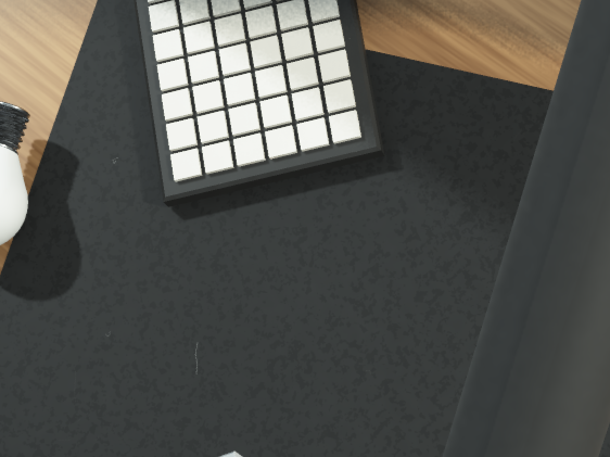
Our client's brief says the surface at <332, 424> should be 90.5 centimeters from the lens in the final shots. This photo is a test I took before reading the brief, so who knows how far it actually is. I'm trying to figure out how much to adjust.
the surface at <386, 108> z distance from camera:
125.6 centimeters.
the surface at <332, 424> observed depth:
120.9 centimeters.
